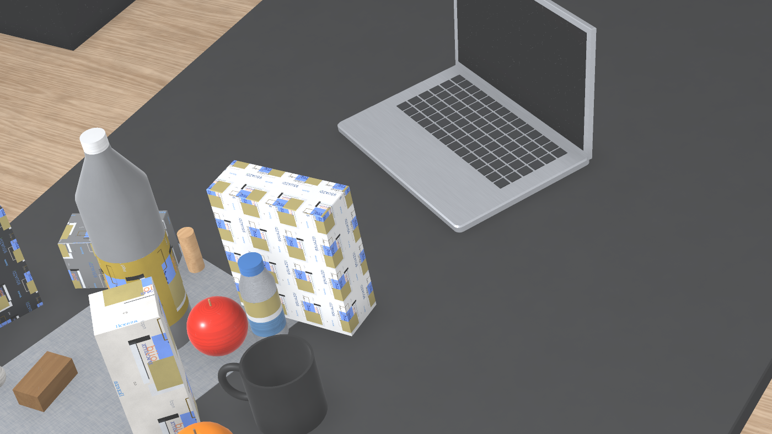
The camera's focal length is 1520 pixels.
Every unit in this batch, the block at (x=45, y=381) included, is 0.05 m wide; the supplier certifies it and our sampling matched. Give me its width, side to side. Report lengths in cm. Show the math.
True size = 5.0 cm (as stated)
Answer: 5.0 cm
